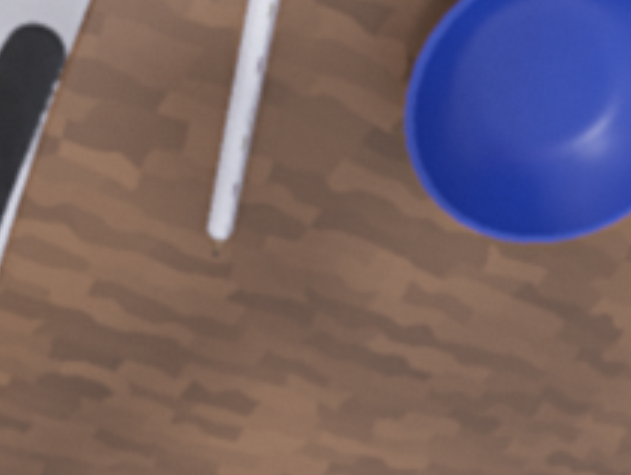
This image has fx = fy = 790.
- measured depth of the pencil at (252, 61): 27 centimetres.
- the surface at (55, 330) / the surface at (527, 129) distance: 22.4 centimetres.
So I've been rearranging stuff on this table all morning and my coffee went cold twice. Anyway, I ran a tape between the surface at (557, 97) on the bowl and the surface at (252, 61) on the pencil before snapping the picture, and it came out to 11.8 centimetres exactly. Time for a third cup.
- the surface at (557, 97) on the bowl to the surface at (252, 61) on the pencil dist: 11.8 centimetres.
